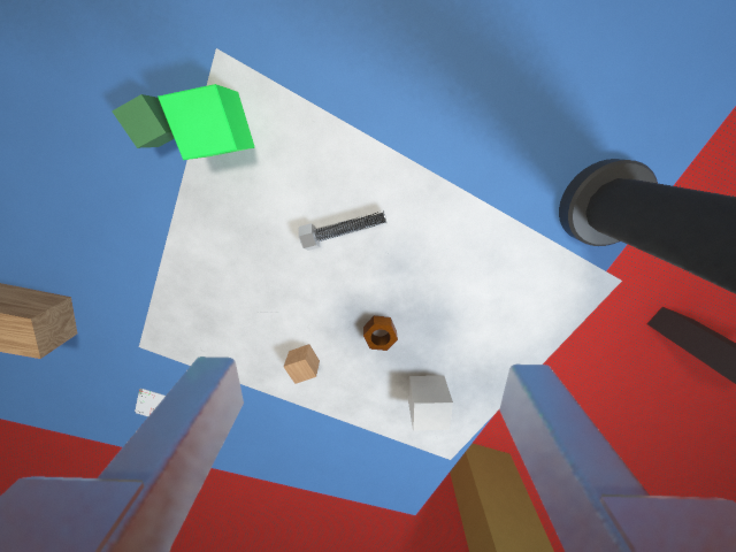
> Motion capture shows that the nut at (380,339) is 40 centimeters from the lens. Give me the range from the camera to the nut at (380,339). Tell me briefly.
Depth: 40 centimeters.
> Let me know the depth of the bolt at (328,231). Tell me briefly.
The depth is 33 centimeters.
